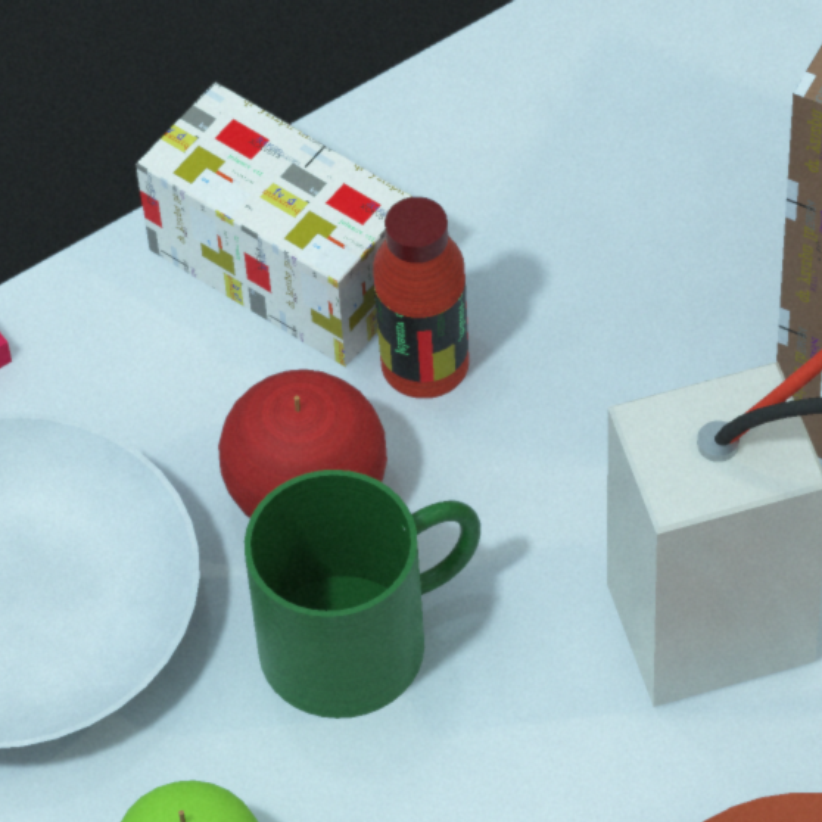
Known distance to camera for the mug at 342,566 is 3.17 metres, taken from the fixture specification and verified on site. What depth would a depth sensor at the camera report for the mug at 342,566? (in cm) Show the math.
Distance ~ 317.0 cm (your figure)
There's nothing to calculate: the depth is 317.0 cm.
